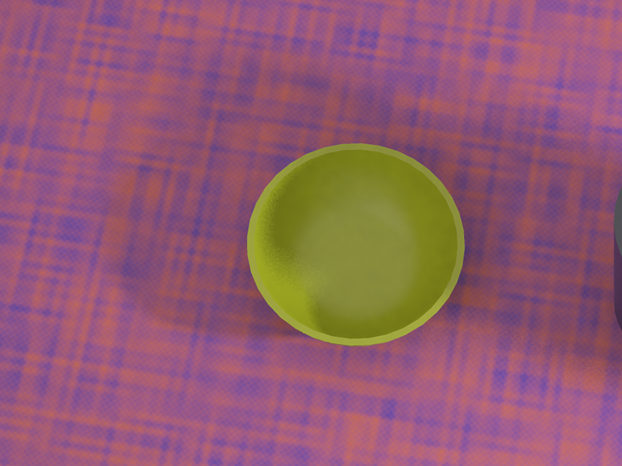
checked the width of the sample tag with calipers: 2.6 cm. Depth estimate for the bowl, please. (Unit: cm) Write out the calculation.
Physical span ≈ 9.2 cm
Opposite edges: (281, 170), (429, 318)
Span in pixels = √((429 - 281)² + (318 - 170)²) = 209 px
Focal length ≈ 2100 px
Distance = focal length · physical span / span in pixels = 2100 · 9.2 / 209 = 92.4 cm
